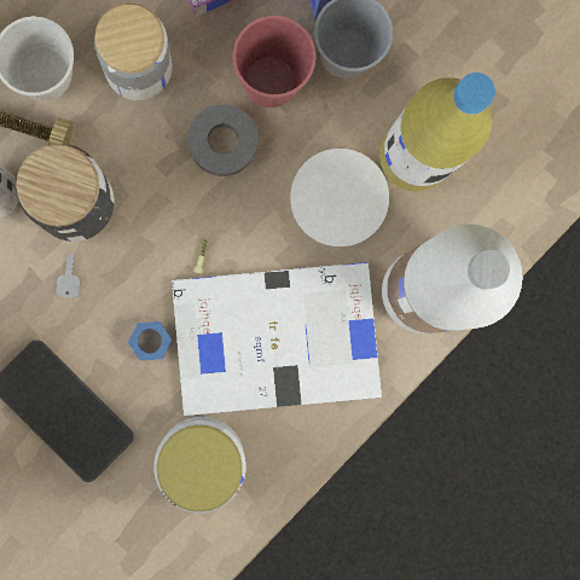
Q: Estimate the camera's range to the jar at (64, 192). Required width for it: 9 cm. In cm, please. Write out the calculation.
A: Real span ≈ 7.8 cm
Edge pixels: (35, 222), (95, 162)
Apparent span = √((95 - 35)² + (222 - 162)²) = 85 px
Focal length ≈ 1200 px
Depth = focal length × real span / apparent span = 1200 × 7.8 / 85 = 110.1 cm
